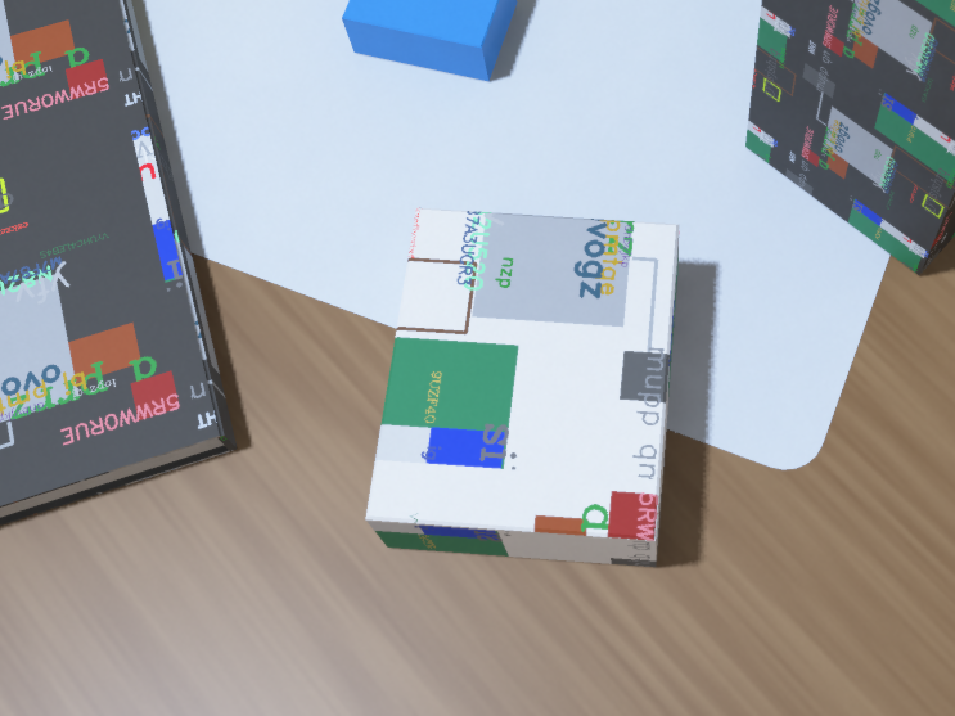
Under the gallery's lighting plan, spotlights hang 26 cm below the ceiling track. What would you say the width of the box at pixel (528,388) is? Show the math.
Depth ≈ 34.1 cm
Edge pixels: (389, 375), (668, 395)
Span in pixels = √((668 - 389)² + (395 - 375)²) = 280 px
Focal length ≈ 1340 px
True span = depth · span in pixels / focal length = 34.1 · 280 / 1340 = 7.1 cm
